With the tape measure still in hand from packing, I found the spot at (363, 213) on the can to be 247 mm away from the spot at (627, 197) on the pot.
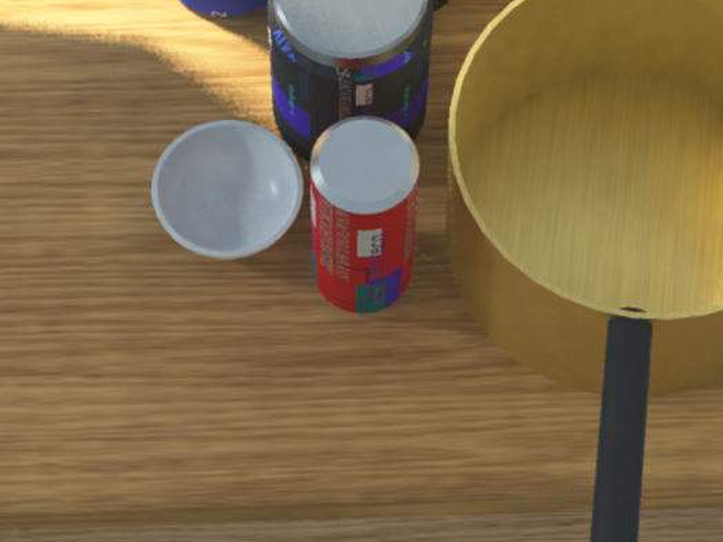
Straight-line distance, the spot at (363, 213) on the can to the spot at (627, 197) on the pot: 247 mm.
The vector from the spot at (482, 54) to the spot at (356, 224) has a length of 148 mm.
